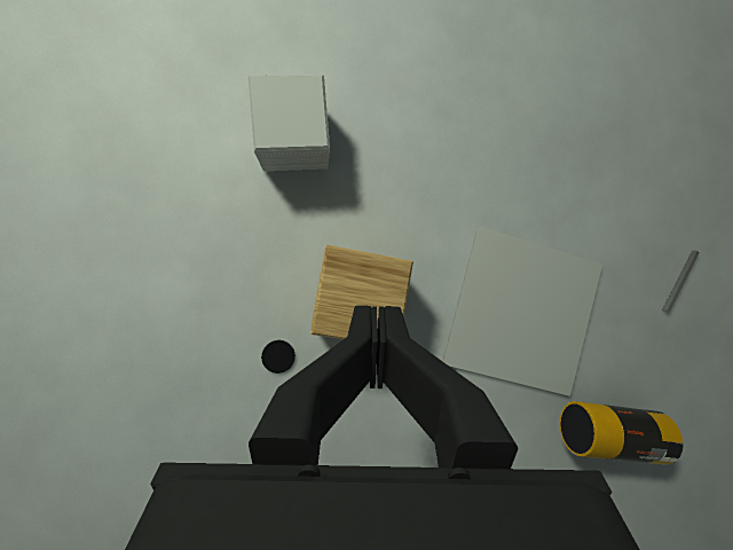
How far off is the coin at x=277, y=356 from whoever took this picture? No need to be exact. approx. 23 centimetres
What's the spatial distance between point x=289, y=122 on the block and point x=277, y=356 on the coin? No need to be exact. approx. 13 centimetres
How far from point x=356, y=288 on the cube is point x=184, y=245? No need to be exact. approx. 11 centimetres
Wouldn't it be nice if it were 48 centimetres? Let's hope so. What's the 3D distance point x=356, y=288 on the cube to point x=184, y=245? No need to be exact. approx. 11 centimetres
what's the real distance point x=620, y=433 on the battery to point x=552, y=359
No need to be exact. approx. 5 centimetres
